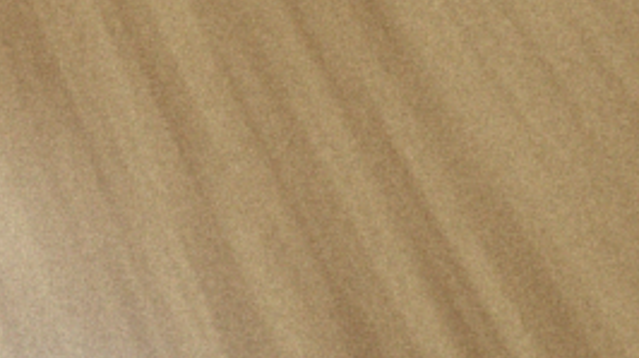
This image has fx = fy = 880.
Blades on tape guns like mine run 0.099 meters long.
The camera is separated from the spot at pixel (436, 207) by 0.161 meters.
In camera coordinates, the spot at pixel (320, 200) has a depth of 0.168 meters.
